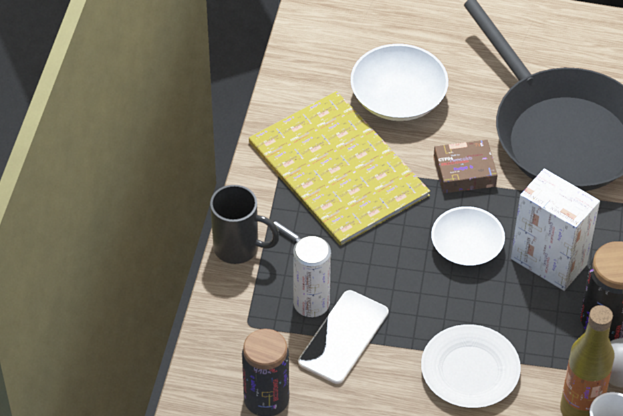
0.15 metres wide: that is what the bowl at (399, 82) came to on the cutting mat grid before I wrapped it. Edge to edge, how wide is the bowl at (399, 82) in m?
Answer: 0.15 metres
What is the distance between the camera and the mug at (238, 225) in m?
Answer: about 2.82 metres
